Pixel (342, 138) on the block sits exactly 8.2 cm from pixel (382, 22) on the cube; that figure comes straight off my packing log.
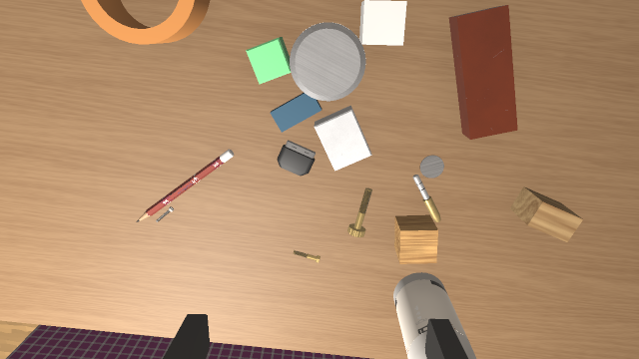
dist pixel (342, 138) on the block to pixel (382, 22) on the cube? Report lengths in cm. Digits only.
8.2
